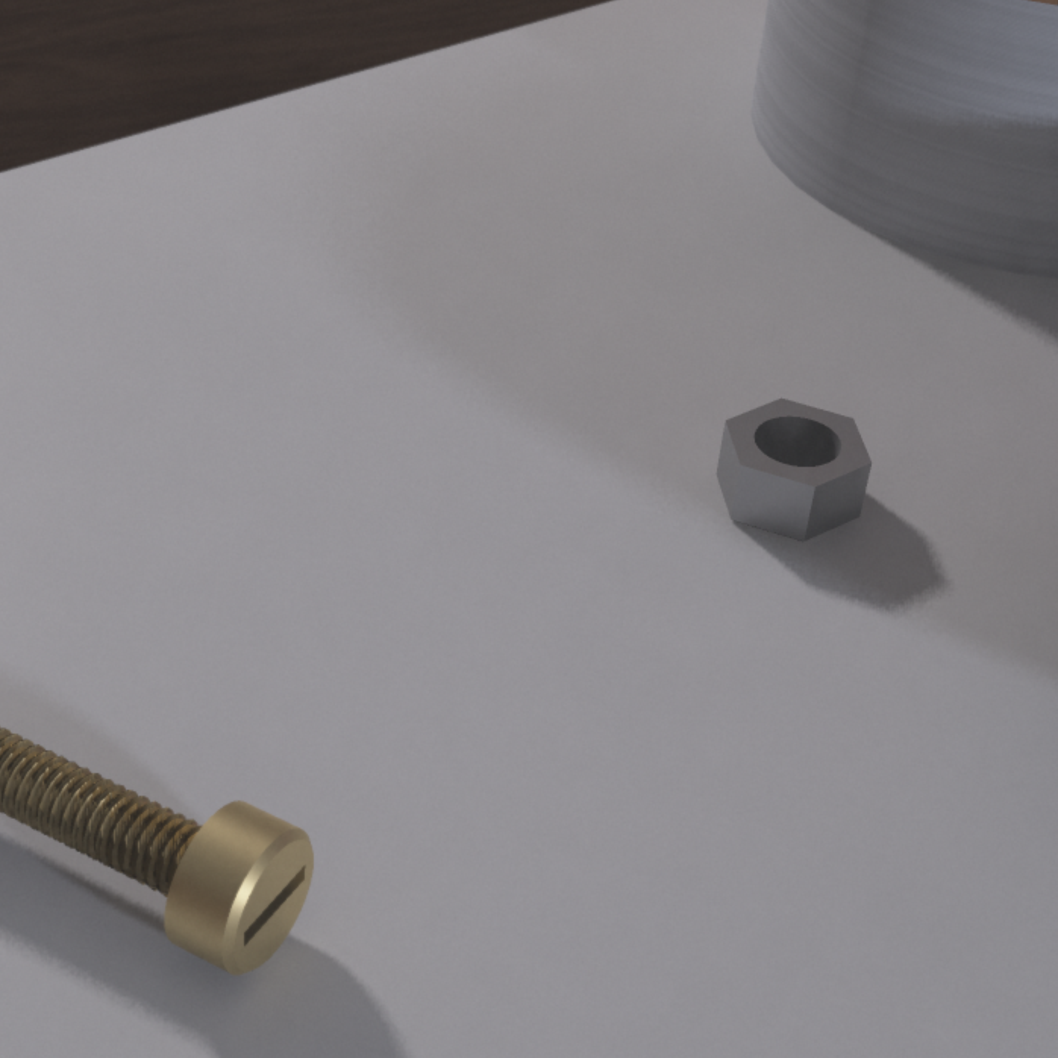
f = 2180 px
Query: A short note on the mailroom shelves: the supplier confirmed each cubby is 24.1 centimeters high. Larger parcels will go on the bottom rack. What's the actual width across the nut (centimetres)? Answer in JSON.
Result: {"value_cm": 1.8}
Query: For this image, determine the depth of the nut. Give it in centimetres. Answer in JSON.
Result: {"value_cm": 26}
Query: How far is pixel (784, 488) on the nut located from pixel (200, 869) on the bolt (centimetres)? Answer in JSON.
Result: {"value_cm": 9.6}
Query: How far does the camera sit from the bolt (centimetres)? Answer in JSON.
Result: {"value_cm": 20.1}
